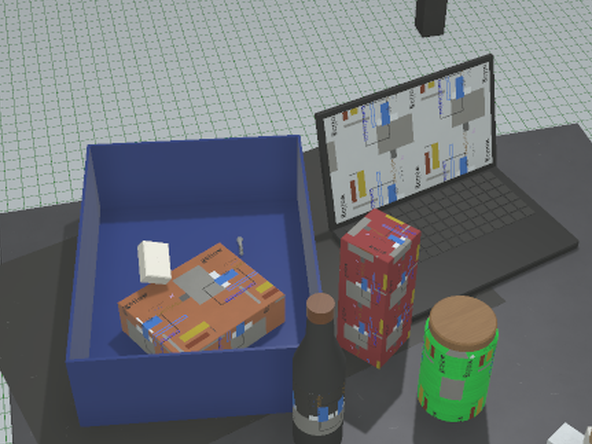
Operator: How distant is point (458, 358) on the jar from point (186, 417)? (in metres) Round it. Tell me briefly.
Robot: 0.34 m
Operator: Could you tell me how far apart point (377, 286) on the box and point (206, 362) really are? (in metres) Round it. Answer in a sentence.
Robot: They're about 0.22 m apart.
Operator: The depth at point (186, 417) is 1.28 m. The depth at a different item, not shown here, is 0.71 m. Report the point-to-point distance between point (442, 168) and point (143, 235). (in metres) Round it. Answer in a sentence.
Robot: It comes to 0.45 m.
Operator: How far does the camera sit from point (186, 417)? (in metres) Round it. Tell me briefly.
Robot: Based on your figure, 1.28 m.
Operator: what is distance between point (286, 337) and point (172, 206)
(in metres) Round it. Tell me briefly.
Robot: Straight line: 0.31 m.
